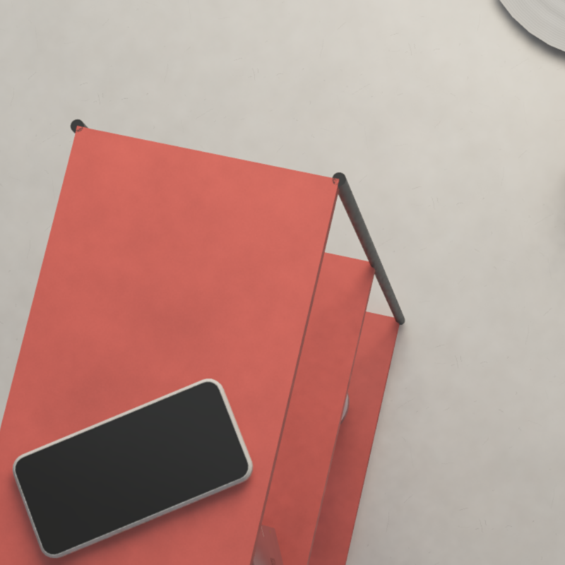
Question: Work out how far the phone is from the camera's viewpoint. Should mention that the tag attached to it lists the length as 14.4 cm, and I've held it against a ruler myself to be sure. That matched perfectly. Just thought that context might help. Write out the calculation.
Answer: True size ≈ 14.4 cm (your figure)
Endpoints: (26, 511), (237, 424)
Apparent size = √((237 − 26)² + (511 − 424)²) = 228 px
Focal length ≈ 1850 px
Depth = focal length × true size / apparent size = 1850 × 14.4 / 228 = 116.8 cm
